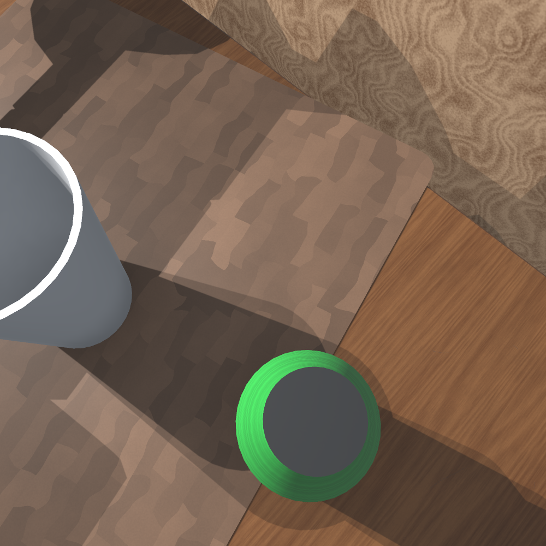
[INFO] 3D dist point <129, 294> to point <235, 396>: 8 cm.
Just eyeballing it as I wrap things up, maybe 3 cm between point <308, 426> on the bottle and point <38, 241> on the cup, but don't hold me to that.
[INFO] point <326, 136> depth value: 29 cm.
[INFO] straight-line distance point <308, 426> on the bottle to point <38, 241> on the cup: 17 cm.
